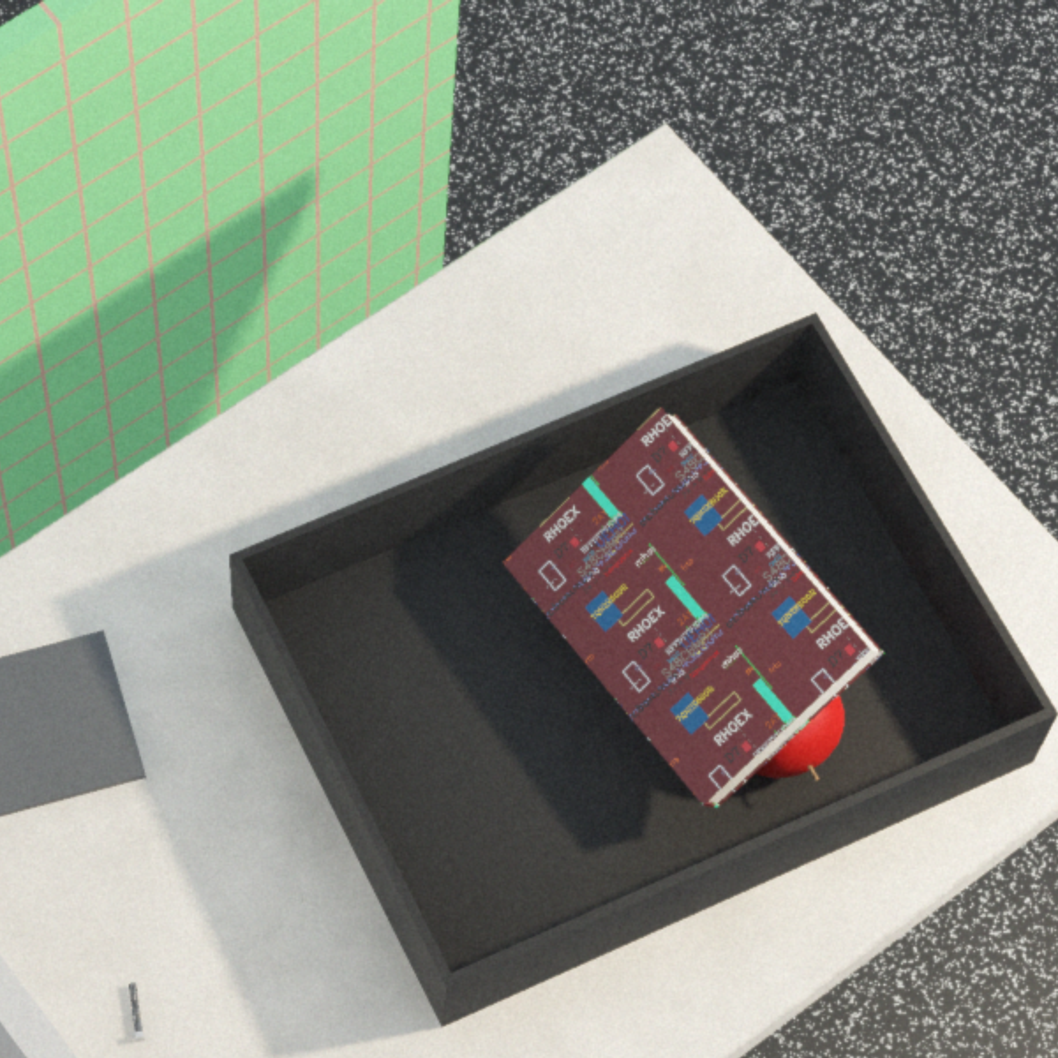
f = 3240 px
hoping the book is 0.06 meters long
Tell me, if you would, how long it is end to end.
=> About 0.2 meters.
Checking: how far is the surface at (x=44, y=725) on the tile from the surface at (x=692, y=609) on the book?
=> About 0.4 meters.
